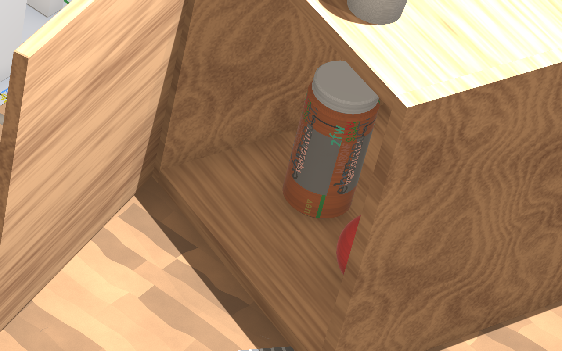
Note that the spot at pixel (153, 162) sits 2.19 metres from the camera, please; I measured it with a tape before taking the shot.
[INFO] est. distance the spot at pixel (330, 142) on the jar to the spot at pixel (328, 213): 0.09 metres
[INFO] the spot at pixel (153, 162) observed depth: 2.19 metres
